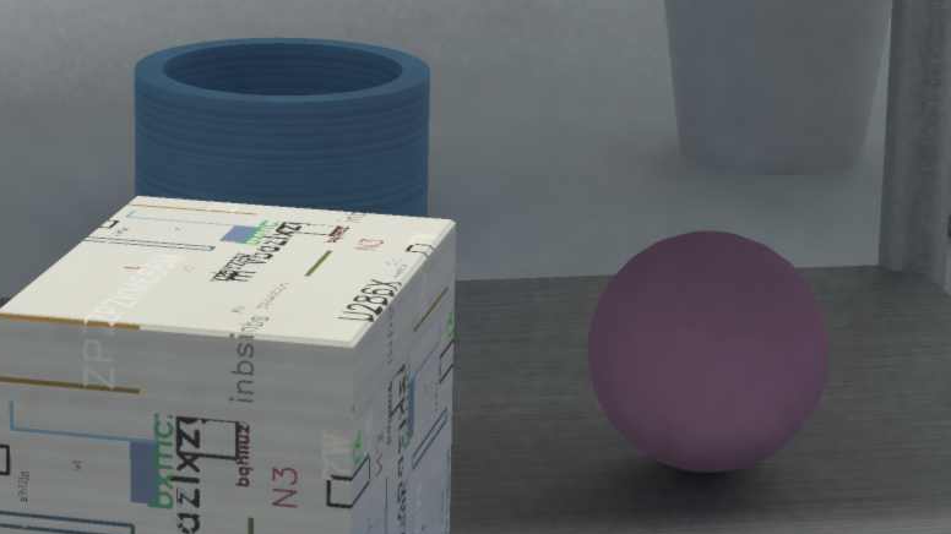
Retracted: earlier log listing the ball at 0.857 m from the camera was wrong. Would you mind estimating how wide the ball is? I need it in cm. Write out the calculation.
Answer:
Depth: about 76.7 cm
Edges: (601, 405), (816, 297)
Apparent size = sqrt((816 - 601)^2 + (405 - 297)^2) = 241 px
Focal length: about 3300 px
True size = depth * apparent size / focal length = 76.7 * 241 / 3300 = 5.6 cm
